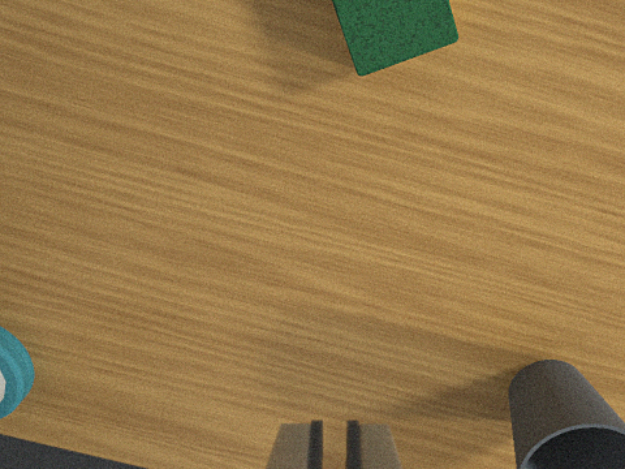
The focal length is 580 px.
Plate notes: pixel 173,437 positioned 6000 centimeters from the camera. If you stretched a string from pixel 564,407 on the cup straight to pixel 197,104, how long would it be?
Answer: ~32.1 centimeters
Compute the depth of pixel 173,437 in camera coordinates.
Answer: It looks closer to 50.9 centimeters, so I'd double-check that 6000 centimeters.
